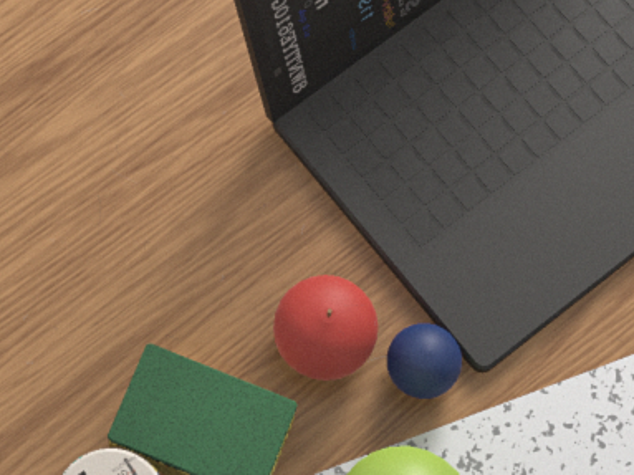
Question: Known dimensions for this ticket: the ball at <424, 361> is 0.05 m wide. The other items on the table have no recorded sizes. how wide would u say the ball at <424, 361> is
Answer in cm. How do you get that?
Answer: Actual span = 5.0 cm, as given
So the width is 5.0 cm.
